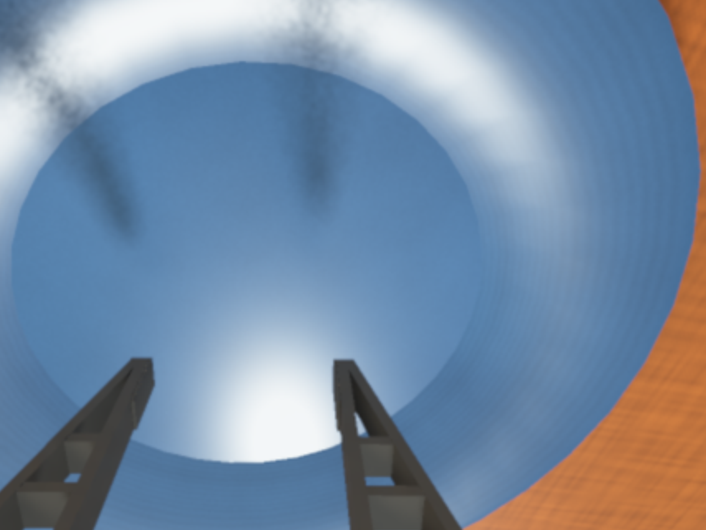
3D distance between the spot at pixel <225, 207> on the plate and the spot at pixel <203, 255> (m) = 0.012
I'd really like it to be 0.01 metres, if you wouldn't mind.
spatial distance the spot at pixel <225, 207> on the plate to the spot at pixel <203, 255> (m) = 0.012
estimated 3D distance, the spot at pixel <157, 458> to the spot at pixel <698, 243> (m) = 0.139
